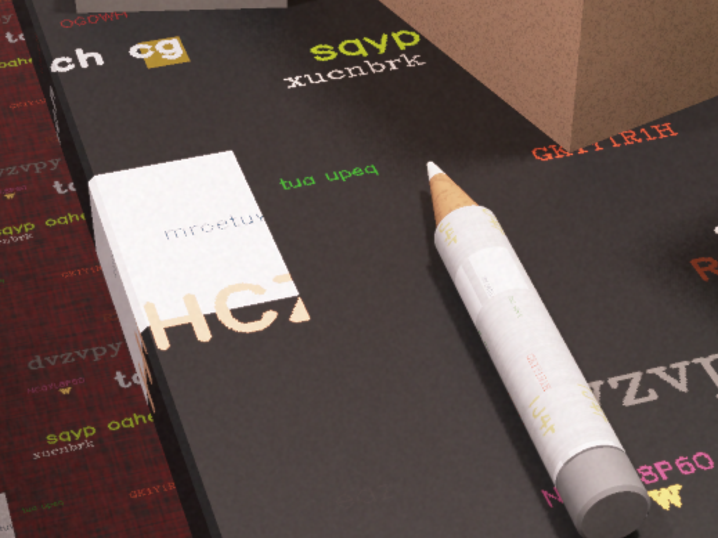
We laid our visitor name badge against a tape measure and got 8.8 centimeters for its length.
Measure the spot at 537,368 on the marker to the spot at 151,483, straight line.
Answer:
96.6 centimeters
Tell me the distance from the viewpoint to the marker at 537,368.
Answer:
42.2 centimeters
